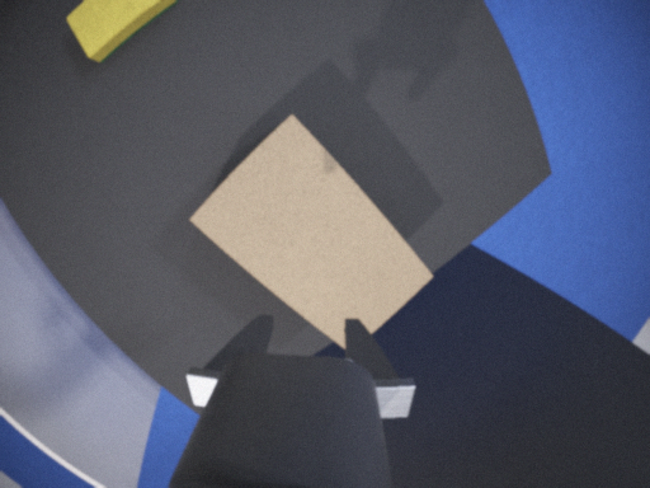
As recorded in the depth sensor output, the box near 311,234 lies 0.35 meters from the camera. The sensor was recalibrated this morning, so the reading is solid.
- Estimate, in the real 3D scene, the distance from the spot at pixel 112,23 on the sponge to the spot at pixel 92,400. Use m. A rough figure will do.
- About 0.78 meters.
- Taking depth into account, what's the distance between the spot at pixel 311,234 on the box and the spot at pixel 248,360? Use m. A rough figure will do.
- About 0.24 meters.
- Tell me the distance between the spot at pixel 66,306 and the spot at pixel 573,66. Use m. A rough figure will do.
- About 3.39 meters.
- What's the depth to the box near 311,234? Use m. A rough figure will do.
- 0.35 meters.
